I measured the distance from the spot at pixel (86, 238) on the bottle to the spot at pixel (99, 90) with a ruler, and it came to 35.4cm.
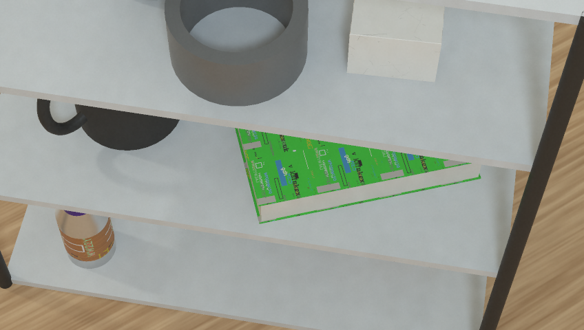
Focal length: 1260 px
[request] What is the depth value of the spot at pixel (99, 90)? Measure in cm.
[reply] 114.9
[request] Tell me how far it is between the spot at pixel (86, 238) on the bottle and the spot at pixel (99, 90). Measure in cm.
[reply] 35.4
